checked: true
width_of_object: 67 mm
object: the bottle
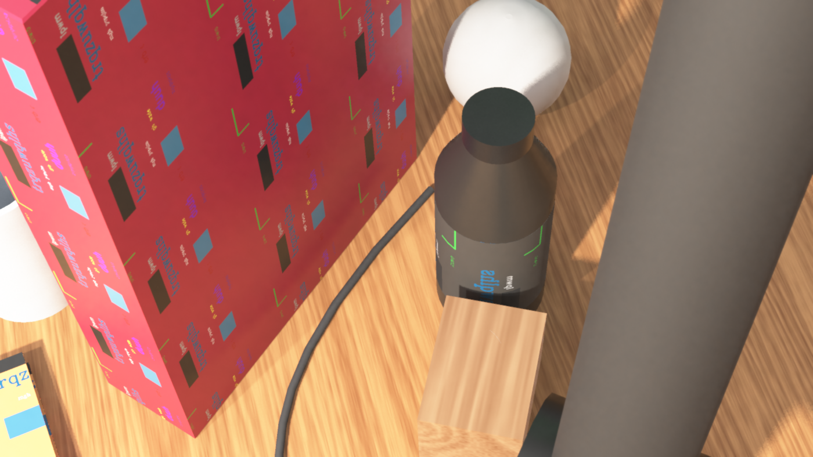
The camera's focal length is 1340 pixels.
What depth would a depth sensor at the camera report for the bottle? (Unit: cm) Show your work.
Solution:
True size = 6.7 cm (from the question)
Edges: (434, 195), (554, 200)
Size in the image = sqrt((554 - 434)**2 + (200 - 195)**2) = 120 px
Distance = focal length * true size / size in the image = 1340 * 6.7 / 120 = 74.8 cm
